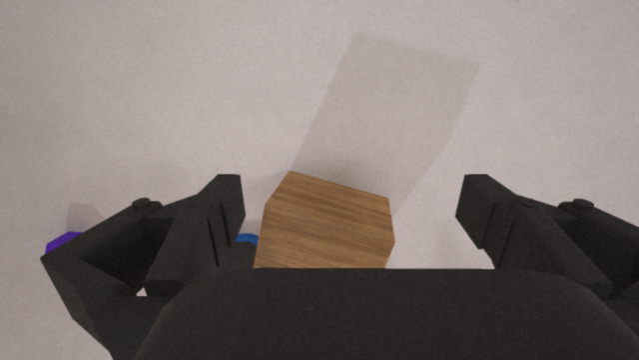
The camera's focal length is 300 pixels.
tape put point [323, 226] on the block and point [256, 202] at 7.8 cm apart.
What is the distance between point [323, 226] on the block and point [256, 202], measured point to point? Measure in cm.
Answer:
7.8 cm
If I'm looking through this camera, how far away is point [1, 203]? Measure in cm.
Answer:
about 24.2 cm
